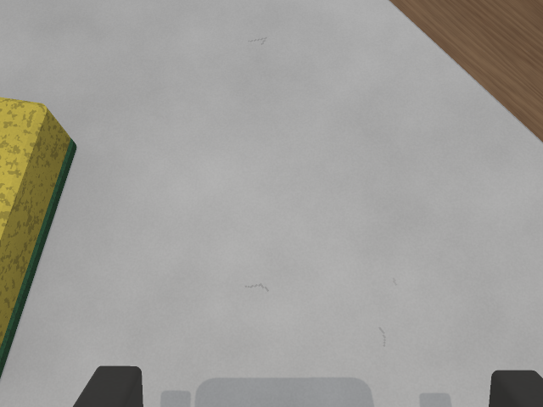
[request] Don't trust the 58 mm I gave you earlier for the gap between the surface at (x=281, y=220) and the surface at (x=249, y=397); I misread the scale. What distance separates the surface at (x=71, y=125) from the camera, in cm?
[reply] 22.6 centimeters.
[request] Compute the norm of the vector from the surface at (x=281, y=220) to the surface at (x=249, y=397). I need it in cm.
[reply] 6.5 centimeters.
